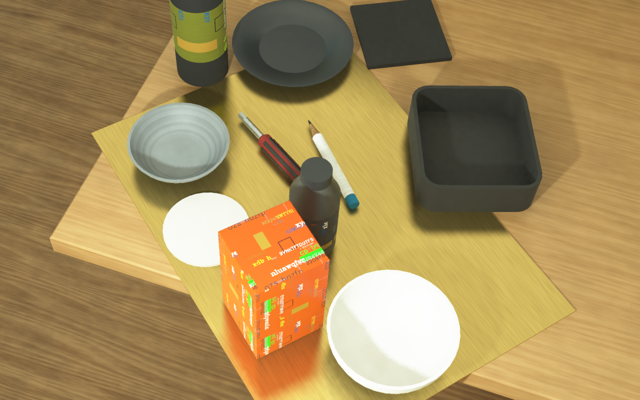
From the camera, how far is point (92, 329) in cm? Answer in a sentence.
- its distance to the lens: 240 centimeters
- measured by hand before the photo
The camera sees point (92, 329) at a depth of 240 centimeters.
